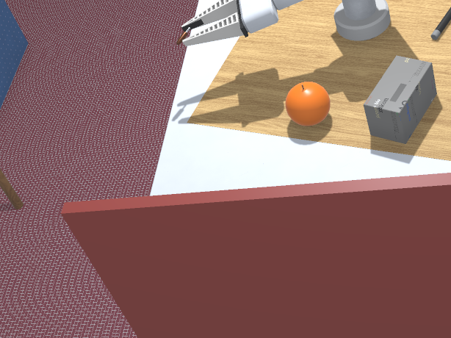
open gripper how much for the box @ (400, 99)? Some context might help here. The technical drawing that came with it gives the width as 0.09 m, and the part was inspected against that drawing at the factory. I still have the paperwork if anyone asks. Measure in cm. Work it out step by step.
True size = 9.0 cm (as stated)
Answer: 9.0 cm
